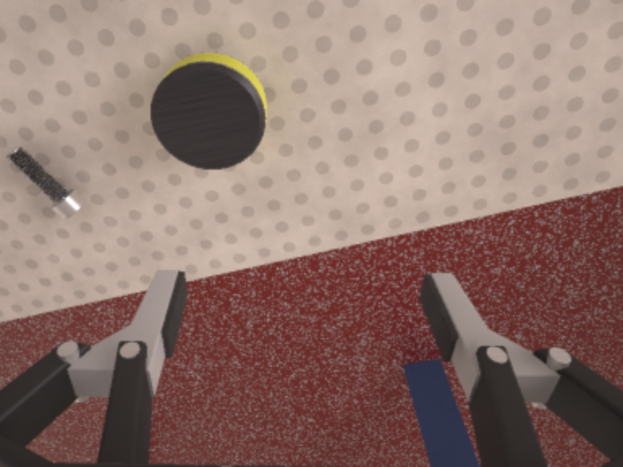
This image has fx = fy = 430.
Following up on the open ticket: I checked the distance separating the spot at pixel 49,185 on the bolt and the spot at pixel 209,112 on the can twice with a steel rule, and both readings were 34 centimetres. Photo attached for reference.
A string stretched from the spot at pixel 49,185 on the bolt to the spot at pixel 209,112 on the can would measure 34 centimetres.
